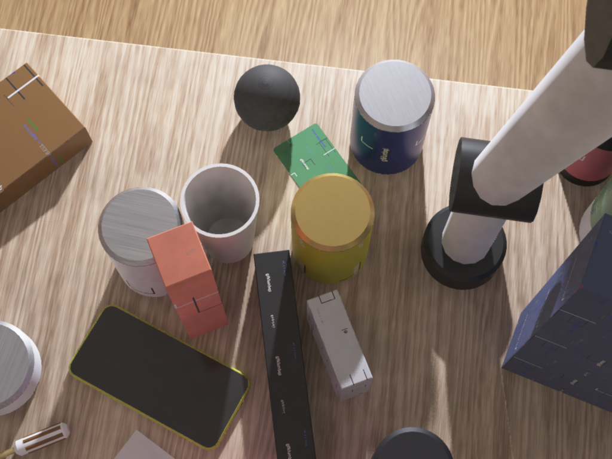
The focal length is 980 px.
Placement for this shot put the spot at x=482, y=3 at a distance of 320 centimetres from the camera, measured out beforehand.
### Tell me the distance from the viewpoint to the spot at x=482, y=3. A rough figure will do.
320 centimetres.

